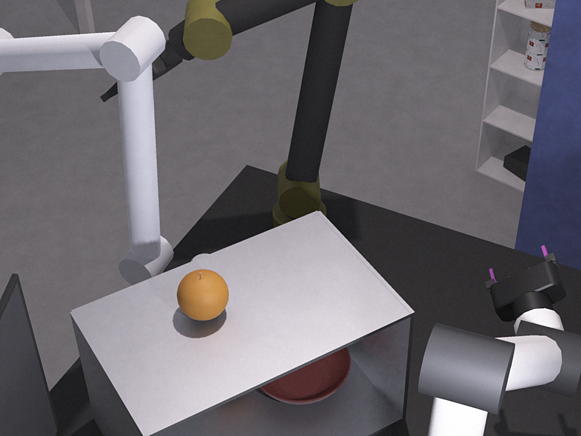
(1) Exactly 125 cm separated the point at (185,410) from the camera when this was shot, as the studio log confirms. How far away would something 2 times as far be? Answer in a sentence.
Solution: That would be 250 cm.
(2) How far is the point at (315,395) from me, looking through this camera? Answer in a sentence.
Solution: Measured from the camera, the point at (315,395) is 153 cm away.
